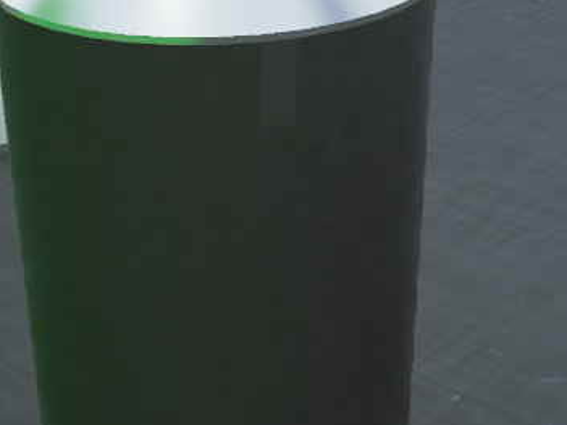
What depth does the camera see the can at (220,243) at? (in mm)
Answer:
162 millimetres.
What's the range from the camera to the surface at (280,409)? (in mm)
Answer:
177 millimetres.
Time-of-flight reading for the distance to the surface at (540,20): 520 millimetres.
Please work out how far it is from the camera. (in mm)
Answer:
520 millimetres.
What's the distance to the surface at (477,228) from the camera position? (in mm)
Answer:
352 millimetres.
